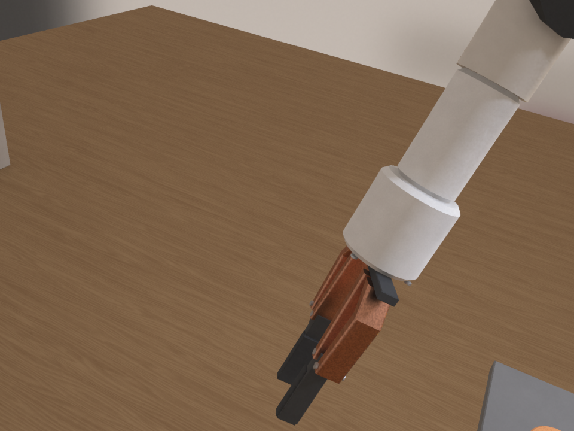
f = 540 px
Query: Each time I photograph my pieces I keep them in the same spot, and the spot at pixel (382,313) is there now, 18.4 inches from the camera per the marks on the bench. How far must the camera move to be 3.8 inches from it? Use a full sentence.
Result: Going by the figure you gave, it's 14.6 inches.
